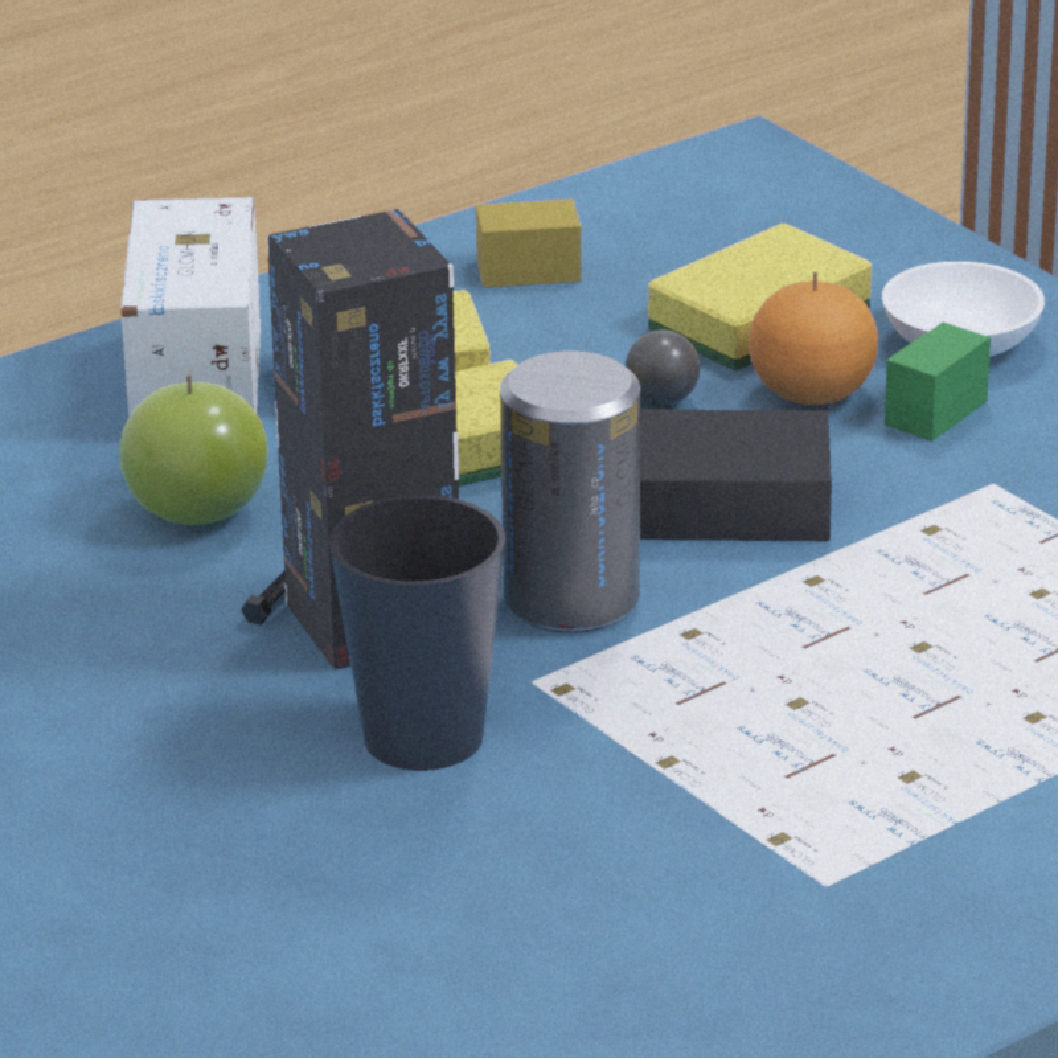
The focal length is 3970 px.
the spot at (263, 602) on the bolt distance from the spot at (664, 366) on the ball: 0.28 m
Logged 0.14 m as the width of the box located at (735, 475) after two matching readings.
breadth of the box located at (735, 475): 0.14 m
